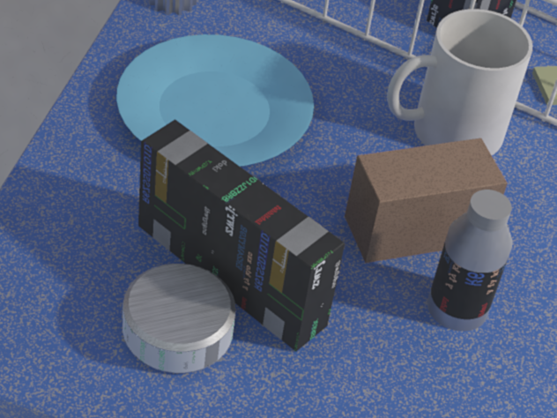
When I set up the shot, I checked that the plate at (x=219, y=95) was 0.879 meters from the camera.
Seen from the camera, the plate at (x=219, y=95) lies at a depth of 0.879 meters.
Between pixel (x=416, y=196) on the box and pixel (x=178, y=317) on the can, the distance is 0.16 meters.
